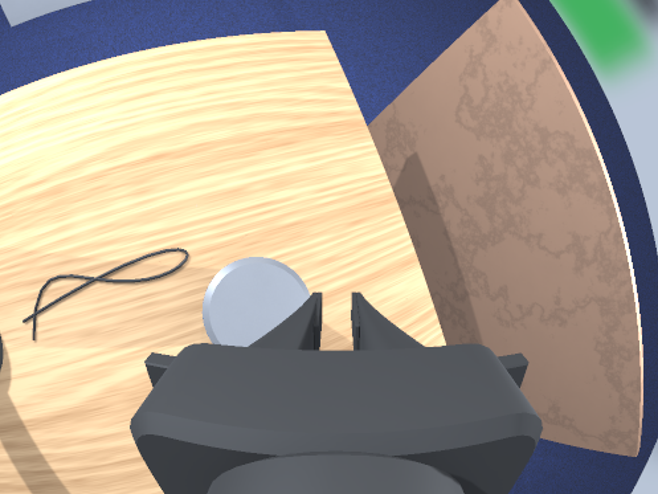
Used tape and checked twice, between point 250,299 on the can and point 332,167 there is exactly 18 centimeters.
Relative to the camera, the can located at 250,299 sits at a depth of 15.4 centimeters.
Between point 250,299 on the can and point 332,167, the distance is 18 centimeters.
